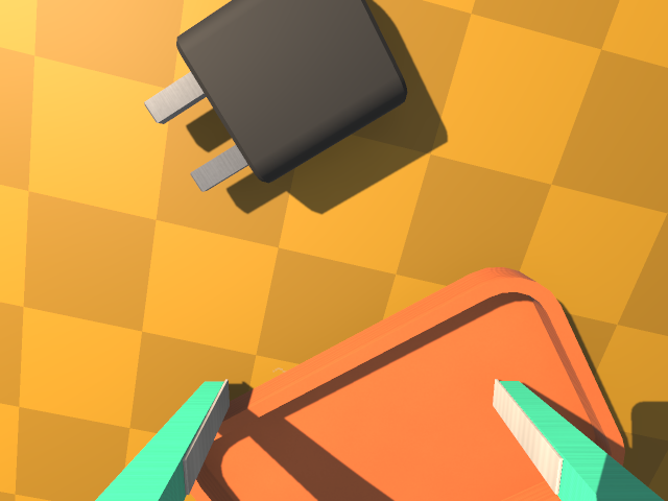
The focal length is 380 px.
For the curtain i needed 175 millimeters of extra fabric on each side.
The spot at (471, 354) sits 133 millimeters from the camera.
